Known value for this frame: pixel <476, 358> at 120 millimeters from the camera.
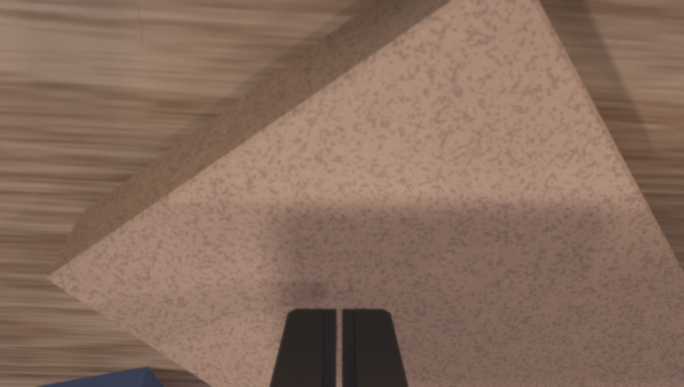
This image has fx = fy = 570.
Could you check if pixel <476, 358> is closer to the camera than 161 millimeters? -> yes
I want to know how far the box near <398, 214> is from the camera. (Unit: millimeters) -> 95
